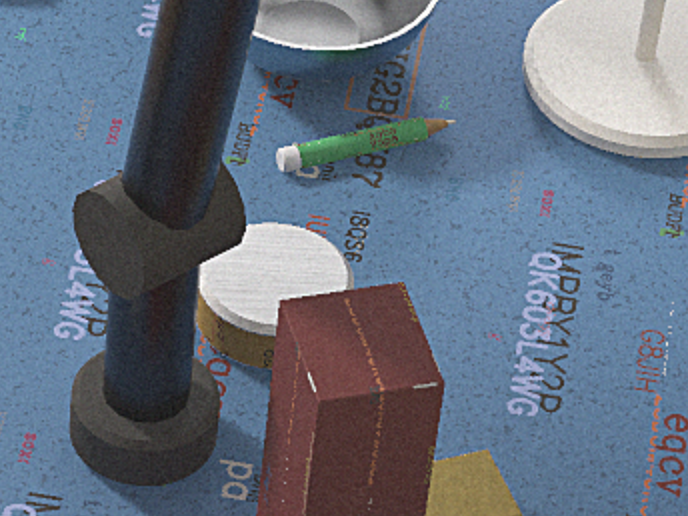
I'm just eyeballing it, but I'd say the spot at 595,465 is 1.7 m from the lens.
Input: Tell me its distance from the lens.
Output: Around 2.26 m.
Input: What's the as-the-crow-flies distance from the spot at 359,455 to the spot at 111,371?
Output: My estimate is 0.2 m.
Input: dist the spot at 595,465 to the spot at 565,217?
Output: My estimate is 0.19 m.
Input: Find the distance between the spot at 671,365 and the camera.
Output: The depth is 2.32 m.
